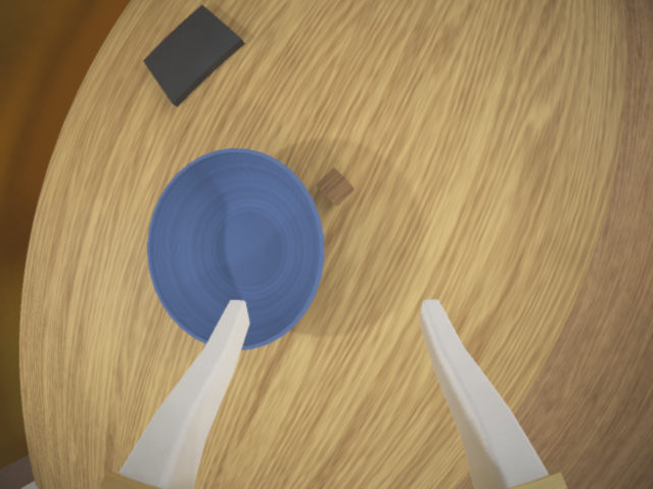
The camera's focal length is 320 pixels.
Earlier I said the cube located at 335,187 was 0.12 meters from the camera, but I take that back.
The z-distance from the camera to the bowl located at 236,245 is 0.255 meters.
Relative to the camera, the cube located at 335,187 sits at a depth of 0.225 meters.
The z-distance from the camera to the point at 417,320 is 0.232 meters.
